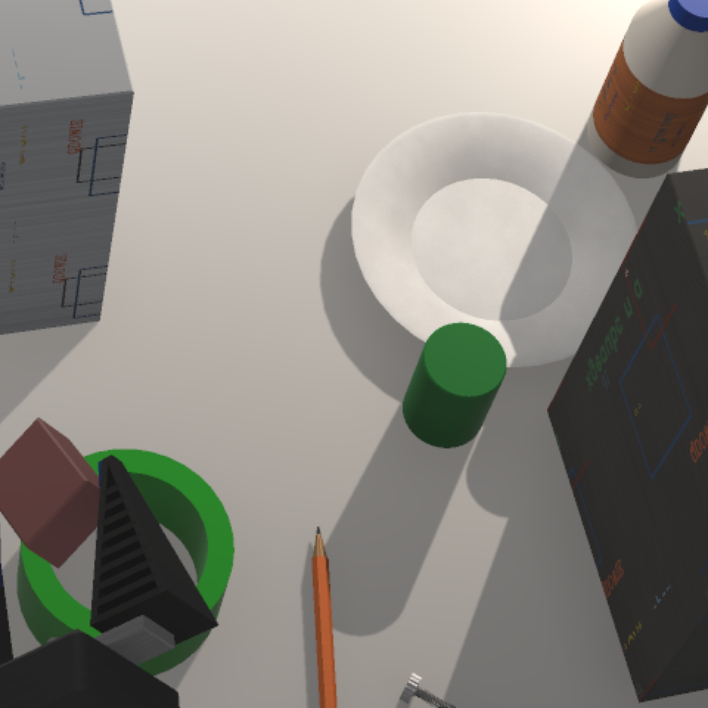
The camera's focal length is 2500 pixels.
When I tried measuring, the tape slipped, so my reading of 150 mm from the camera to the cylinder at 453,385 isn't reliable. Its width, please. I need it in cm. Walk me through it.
Depth ≈ 125.3 cm
Endpoints: (417, 369), (492, 402)
Size in the image = √((492 - 417)² + (402 - 369)²) = 82 px
Real size = depth × size in the image / focal length = 125.3 × 82 / 2500 = 4.1 cm
